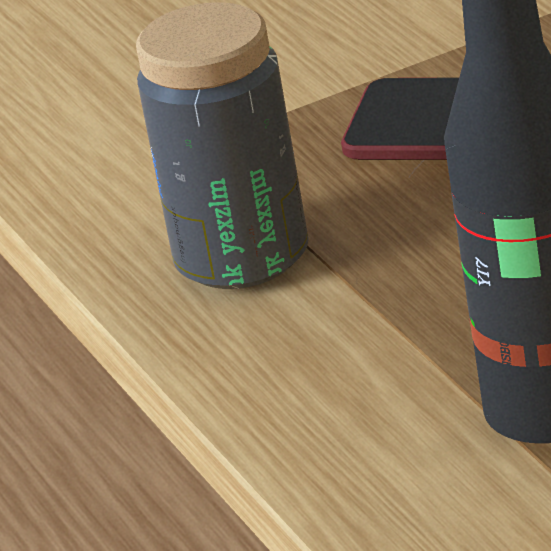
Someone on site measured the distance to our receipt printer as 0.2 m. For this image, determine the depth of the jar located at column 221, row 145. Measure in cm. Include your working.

Real size ≈ 13.4 cm
Edge pixels: (195, 5), (246, 286)
Size in pixels = √((246 − 195)² + (286 − 5)²) = 286 px
Focal length ≈ 3050 px
Distance from the camera = focal length × real size ÷ size in pixels = 3050 × 13.4 ÷ 286 = 142.9 cm
